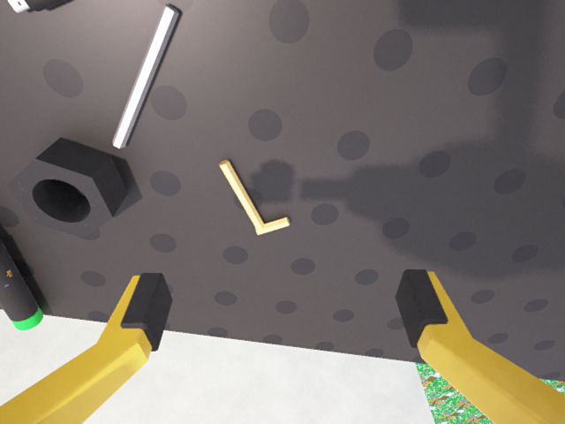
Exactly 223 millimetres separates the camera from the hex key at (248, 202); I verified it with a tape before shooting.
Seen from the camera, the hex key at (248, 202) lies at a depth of 223 millimetres.
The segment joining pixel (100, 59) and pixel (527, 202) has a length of 281 millimetres.
